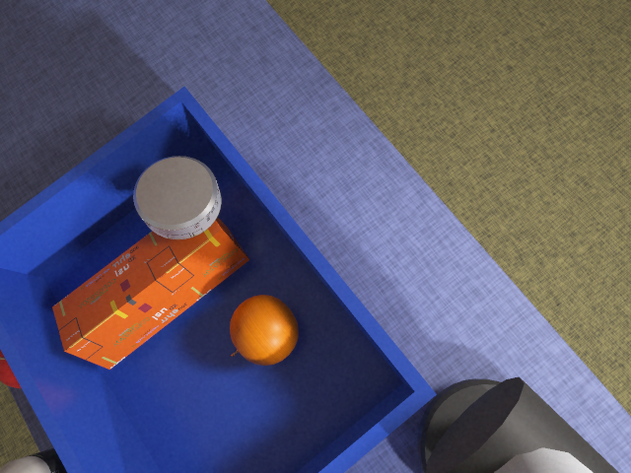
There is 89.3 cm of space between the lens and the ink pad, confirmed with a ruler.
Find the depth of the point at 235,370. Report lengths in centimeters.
Approx. 53.1 cm
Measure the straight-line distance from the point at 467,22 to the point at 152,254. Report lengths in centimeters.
Approx. 133.9 cm
